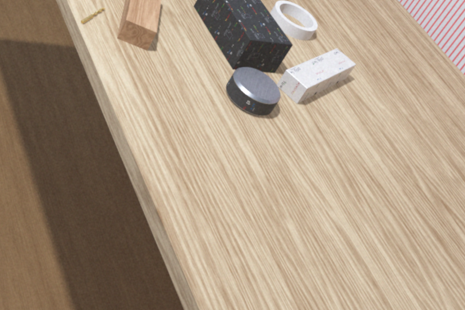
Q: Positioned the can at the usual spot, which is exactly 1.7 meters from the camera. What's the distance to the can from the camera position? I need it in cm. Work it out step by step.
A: Distance from the camera ≈ 170.0 cm (given)
Answer: 170.0 cm
